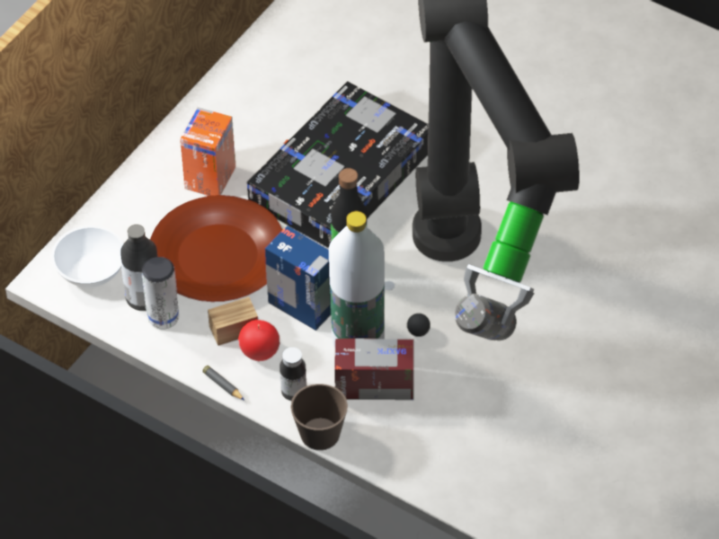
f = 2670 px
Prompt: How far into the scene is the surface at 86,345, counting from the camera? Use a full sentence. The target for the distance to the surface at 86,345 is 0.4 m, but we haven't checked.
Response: In camera coordinates, the surface at 86,345 has a depth of 5.28 m.

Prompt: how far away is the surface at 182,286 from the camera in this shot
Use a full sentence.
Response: The distance between the lens and the surface at 182,286 is 4.49 m.

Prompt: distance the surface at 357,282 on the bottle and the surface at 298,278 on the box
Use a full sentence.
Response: In the real scene, the surface at 357,282 on the bottle and the surface at 298,278 on the box are separated by 0.15 m, point to point.

